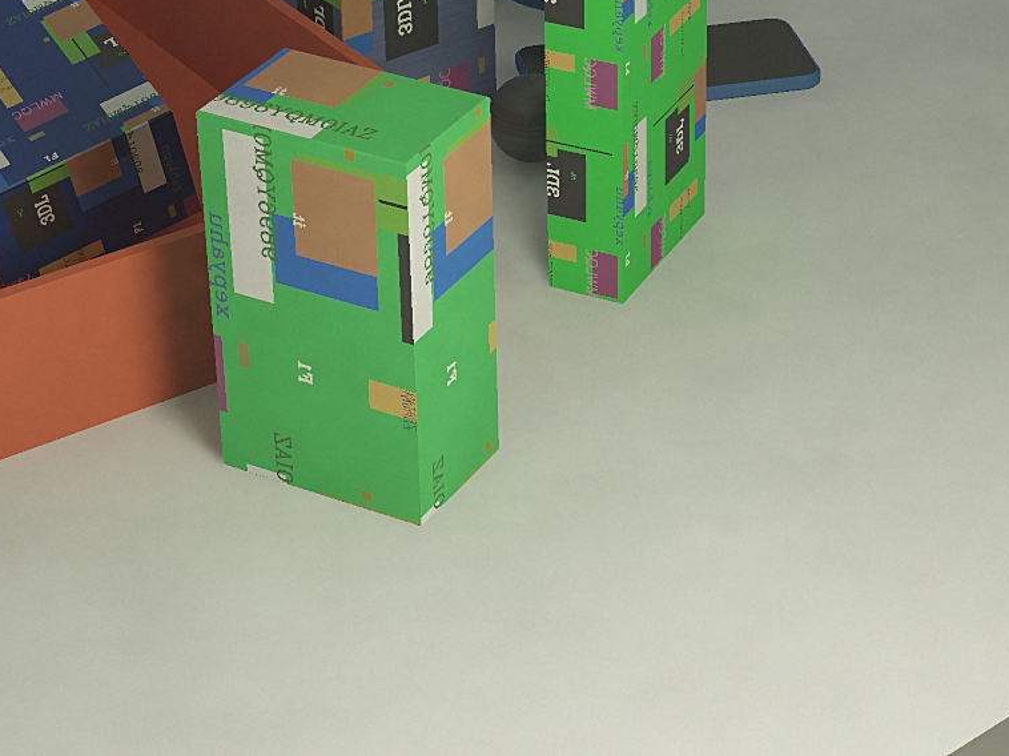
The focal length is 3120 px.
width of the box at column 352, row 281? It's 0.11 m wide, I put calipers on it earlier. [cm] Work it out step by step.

Physical size = 11.0 cm (your figure)
No estimate is needed, so the answer is 11.0 cm.
